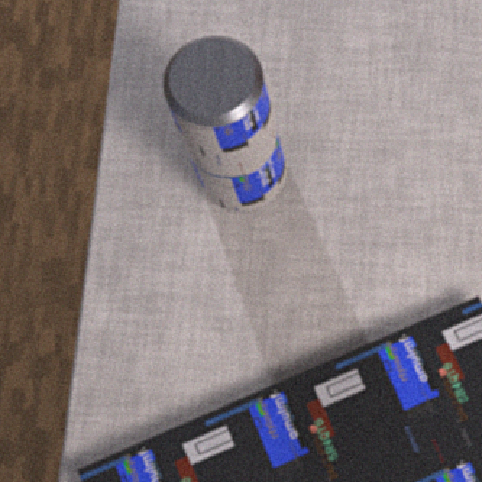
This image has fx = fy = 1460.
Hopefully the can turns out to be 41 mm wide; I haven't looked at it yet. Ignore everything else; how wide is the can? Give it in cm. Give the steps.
Distance ~ 78.1 cm
Endpoints: (184, 141), (271, 106)
Span in the image = sqrt((271 - 184)**2 + (141 - 106)**2) = 94 px
True span = distance * span in the image / focal length = 78.1 * 94 / 1460 = 5.0 cm
